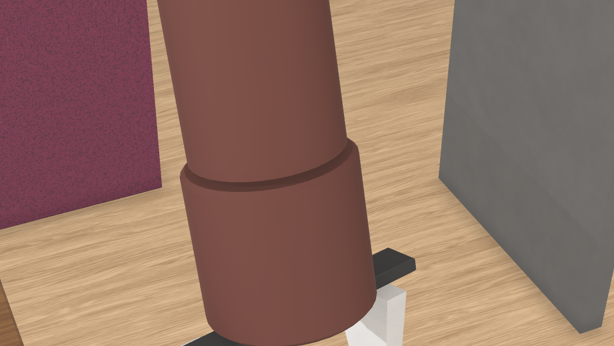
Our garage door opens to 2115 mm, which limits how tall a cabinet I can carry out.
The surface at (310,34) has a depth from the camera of 397 mm.
